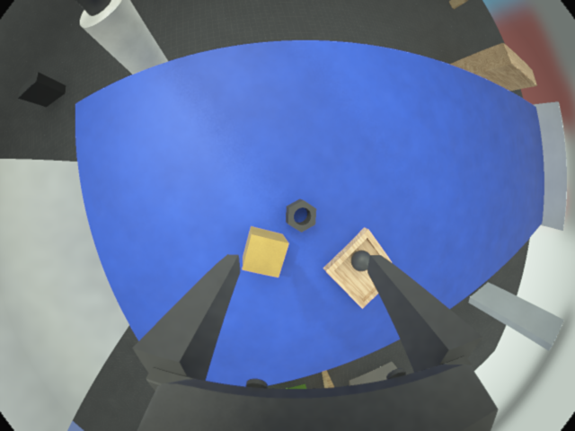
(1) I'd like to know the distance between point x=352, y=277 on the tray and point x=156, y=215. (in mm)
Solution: 269 mm
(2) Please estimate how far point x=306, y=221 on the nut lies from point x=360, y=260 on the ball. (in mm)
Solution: 84 mm
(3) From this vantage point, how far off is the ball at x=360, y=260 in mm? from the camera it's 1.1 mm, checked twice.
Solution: 1.1 mm can't be right. It looks like about 254 mm.
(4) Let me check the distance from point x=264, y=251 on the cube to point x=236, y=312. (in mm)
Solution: 113 mm
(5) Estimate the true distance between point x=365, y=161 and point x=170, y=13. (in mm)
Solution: 1666 mm
